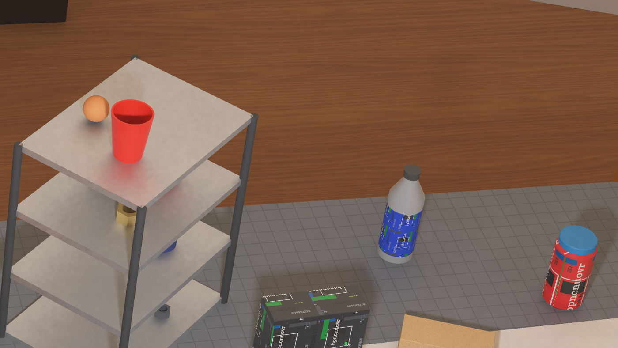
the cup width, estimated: 0.06 metres
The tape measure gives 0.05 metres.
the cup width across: 0.05 metres
